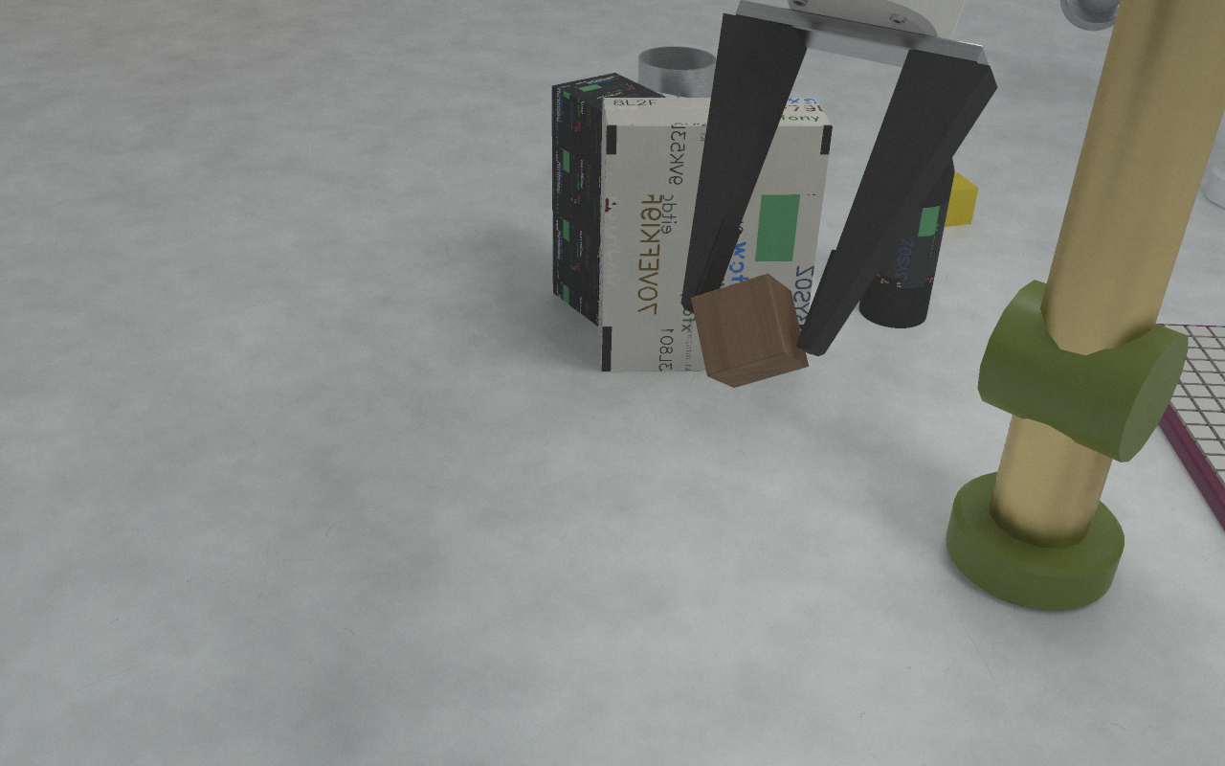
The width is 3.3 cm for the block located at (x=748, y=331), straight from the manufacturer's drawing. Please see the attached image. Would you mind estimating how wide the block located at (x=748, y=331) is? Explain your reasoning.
Real size ≈ 3.3 cm (from the question)
So the width is 3.3 cm.
